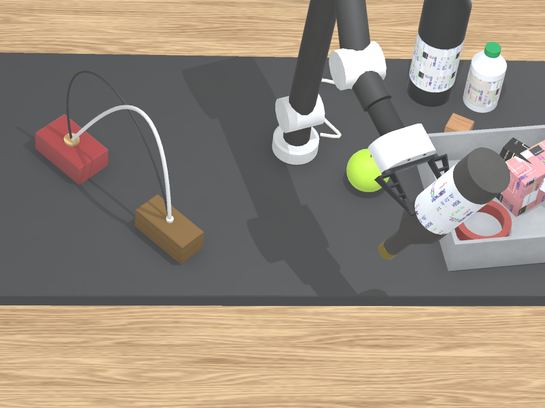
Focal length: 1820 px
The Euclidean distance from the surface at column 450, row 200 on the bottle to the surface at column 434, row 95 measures 0.7 meters.
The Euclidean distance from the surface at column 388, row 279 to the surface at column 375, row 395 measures 1 meter.
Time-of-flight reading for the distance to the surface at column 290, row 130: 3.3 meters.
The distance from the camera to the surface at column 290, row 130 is 3.3 meters.
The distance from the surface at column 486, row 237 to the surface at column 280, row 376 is 1 meter.
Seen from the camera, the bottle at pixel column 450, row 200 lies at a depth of 2.8 meters.
